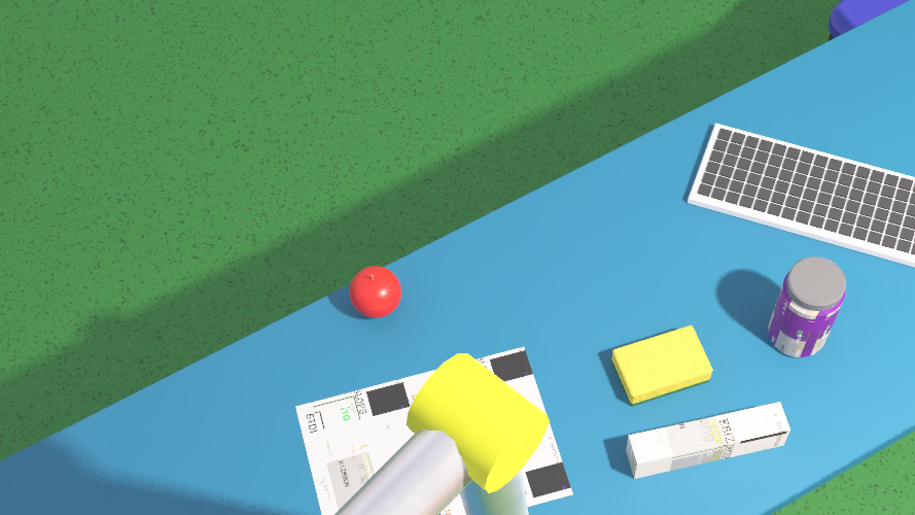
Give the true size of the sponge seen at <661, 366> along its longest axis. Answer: 0.11 m
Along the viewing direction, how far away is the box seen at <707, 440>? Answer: 1.54 m
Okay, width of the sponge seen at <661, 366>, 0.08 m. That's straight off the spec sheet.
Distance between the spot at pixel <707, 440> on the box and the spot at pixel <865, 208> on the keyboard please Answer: 0.43 m
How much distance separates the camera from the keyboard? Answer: 1.77 m
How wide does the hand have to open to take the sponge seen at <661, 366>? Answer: 0.08 m
